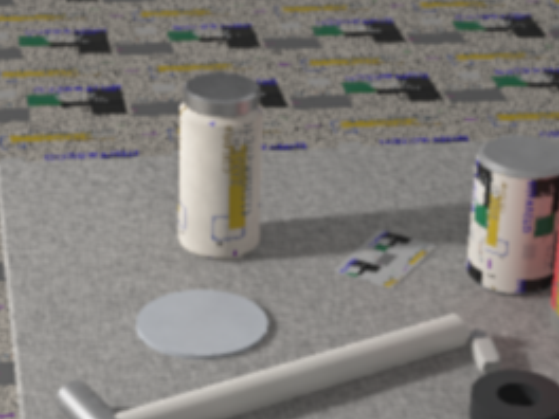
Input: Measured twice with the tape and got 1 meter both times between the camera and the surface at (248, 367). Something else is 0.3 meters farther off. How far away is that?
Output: Going by the figure you gave, it's 1.3 meters.
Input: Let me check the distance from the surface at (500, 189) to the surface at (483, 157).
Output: 0.02 meters
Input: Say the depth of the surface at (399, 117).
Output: Depth: 2.79 meters.
